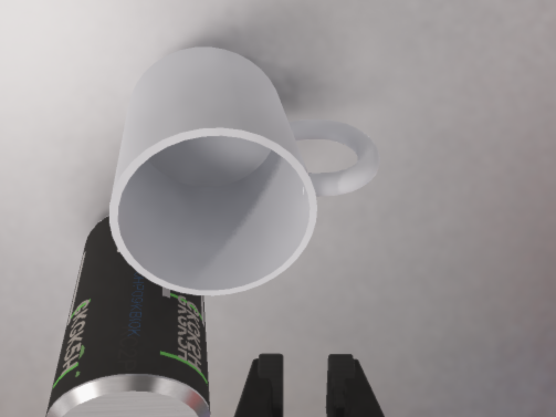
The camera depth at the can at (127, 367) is 7.9 in.
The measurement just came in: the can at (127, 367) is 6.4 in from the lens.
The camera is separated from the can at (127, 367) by 6.4 in.
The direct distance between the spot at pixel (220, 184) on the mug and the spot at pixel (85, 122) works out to 2.4 in.
